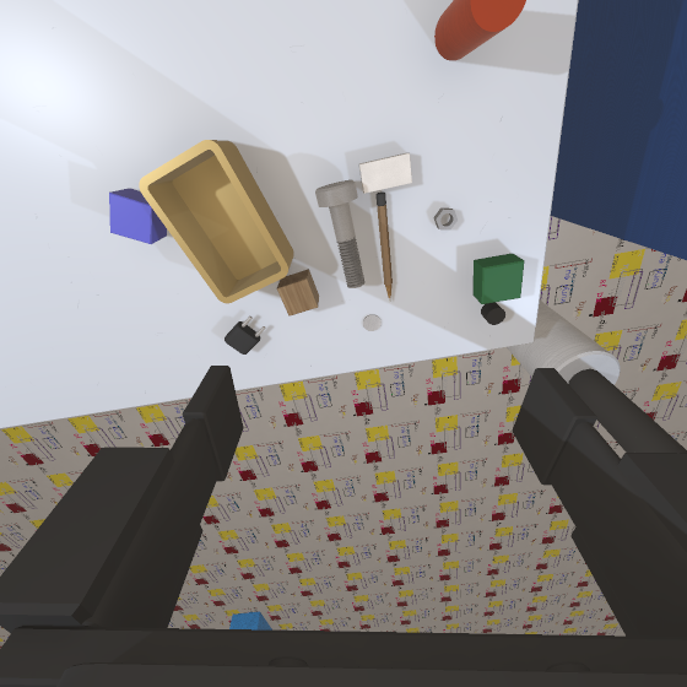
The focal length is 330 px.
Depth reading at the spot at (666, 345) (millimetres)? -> 1182 mm
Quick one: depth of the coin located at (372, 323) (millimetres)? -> 400 mm
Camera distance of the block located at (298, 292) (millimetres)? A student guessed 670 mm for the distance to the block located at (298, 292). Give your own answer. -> 344 mm
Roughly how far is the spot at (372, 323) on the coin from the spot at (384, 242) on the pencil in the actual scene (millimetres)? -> 98 mm
